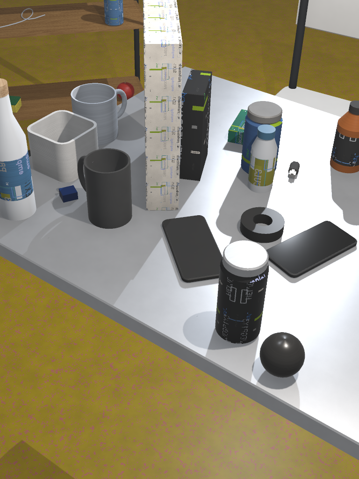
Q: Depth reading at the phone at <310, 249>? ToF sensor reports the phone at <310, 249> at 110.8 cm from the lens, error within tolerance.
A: 110.8 cm
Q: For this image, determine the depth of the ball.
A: 86.6 cm
